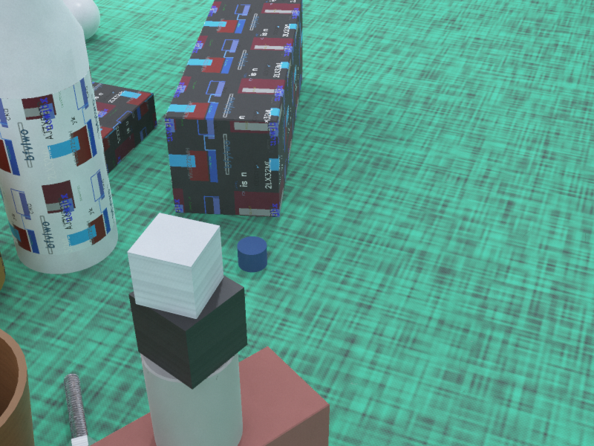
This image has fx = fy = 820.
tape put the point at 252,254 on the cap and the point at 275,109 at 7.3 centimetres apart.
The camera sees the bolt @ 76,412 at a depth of 31.4 centimetres.
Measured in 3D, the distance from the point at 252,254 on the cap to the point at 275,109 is 7.3 centimetres.
